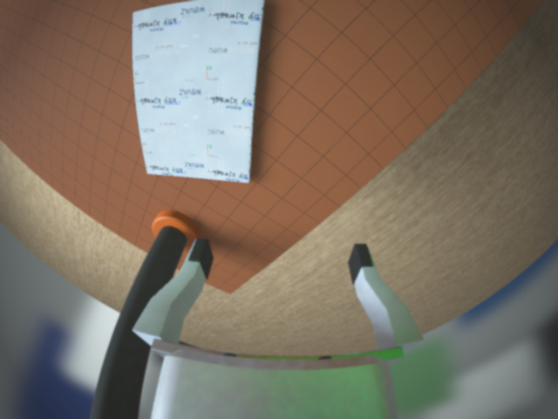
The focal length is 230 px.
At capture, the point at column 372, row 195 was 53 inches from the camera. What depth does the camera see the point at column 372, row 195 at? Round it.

53 inches

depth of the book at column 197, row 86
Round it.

9 inches

